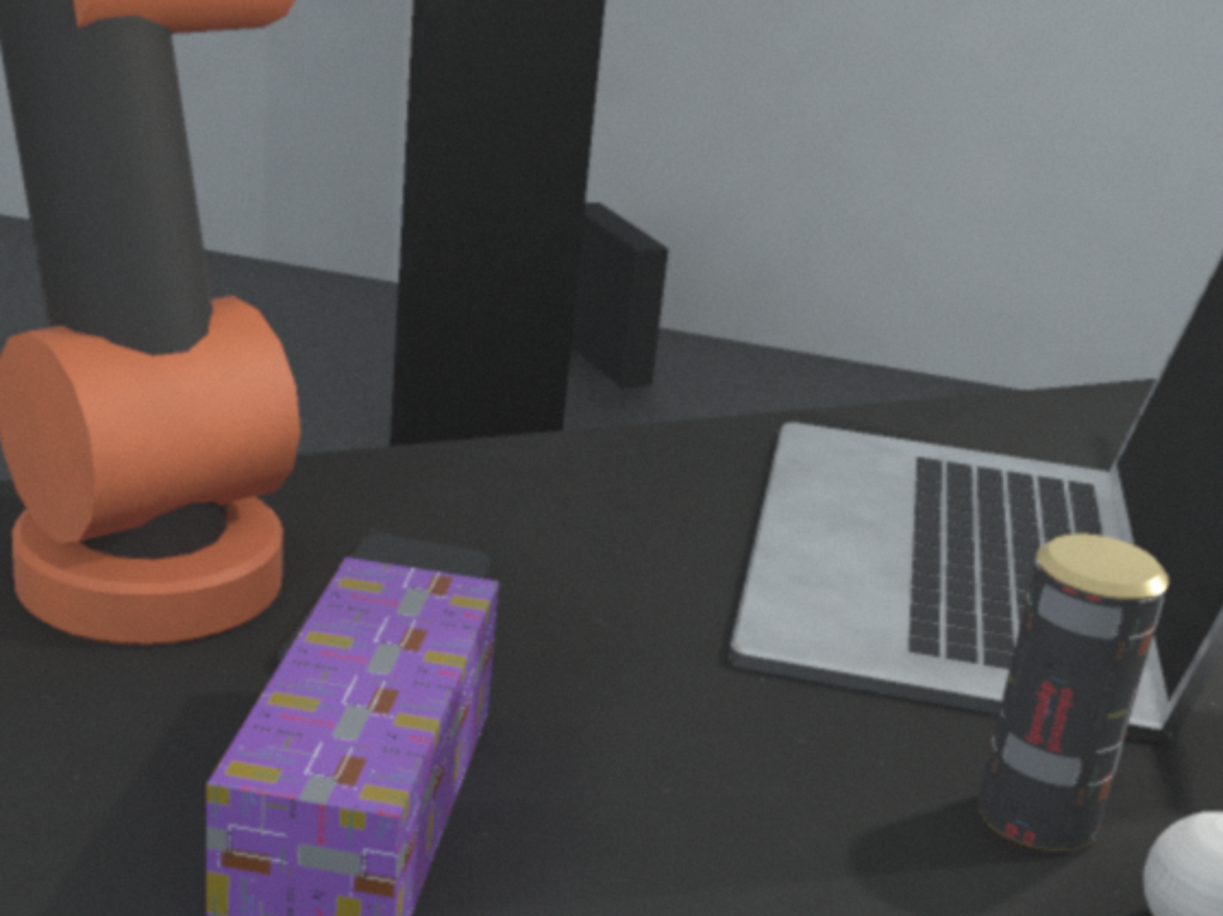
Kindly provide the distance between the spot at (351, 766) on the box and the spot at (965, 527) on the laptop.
20.1 inches
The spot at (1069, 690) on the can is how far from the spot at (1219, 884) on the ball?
3.8 inches
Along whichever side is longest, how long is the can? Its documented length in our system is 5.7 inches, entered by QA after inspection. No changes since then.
5.7 inches
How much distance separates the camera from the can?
29.6 inches
